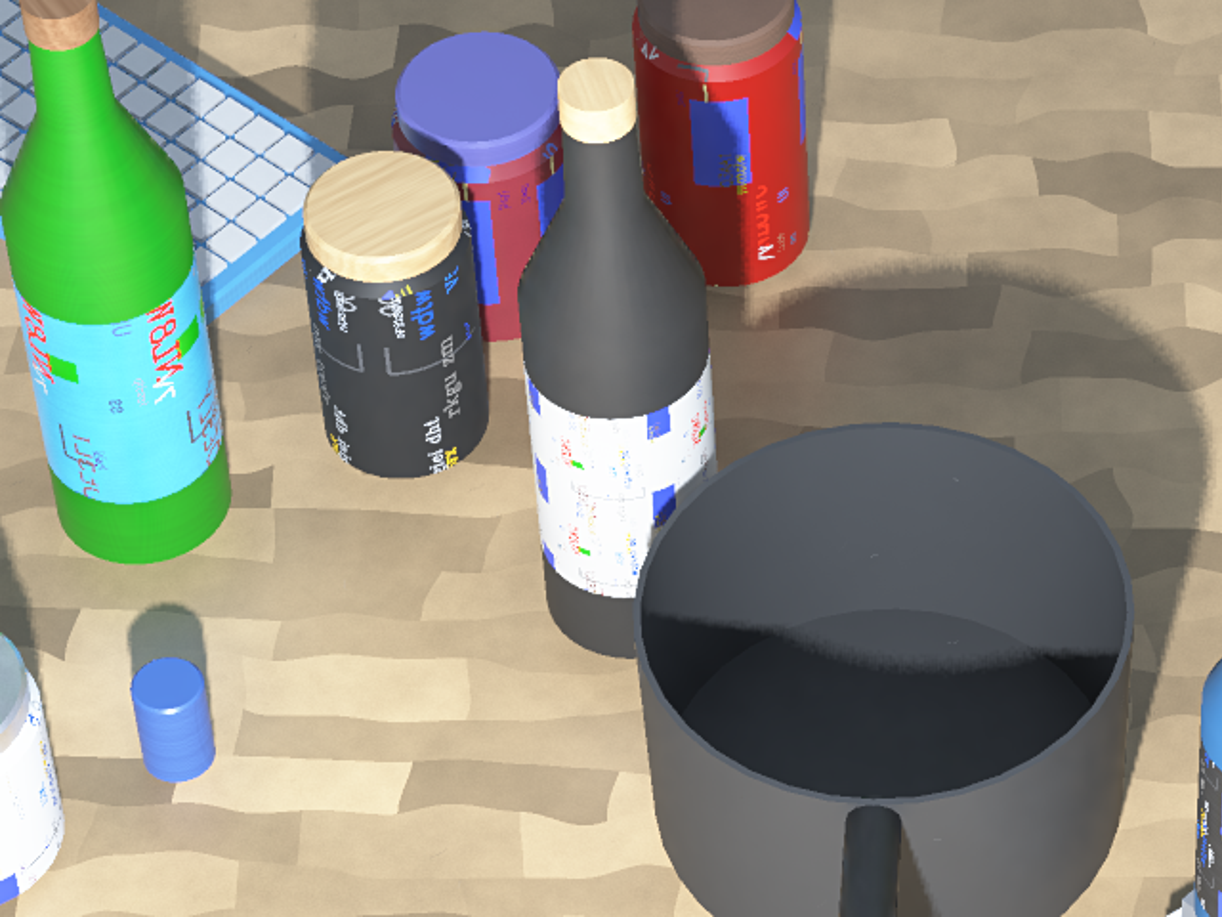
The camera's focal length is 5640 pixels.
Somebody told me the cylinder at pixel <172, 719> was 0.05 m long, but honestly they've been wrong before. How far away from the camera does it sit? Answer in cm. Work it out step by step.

Physical size ≈ 5.3 cm
Endpoints: (162, 658), (183, 780)
Apparent size = √((183 - 162)² + (780 - 658)²) = 124 px
Distance = focal length · physical size / apparent size = 5640 · 5.3 / 124 = 241.1 cm
